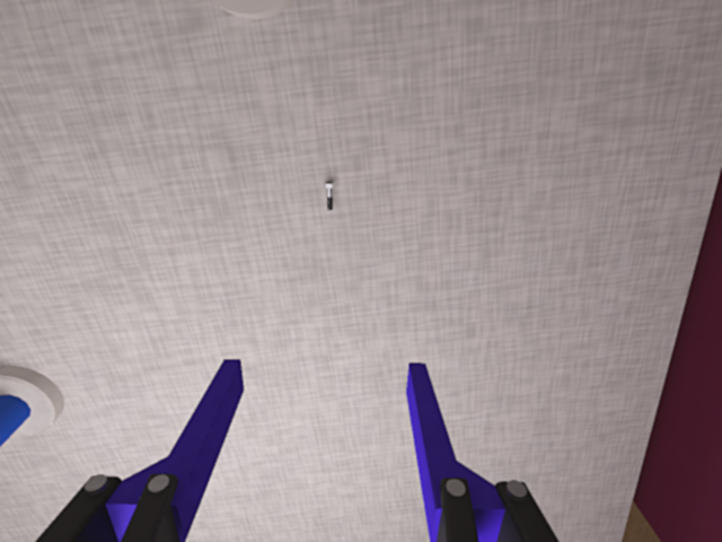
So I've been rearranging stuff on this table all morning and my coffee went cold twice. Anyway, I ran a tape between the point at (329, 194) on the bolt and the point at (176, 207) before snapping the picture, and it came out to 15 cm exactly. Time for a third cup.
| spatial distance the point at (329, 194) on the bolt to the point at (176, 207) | 15 cm |
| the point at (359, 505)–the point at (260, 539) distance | 17 cm |
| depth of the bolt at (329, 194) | 38 cm |
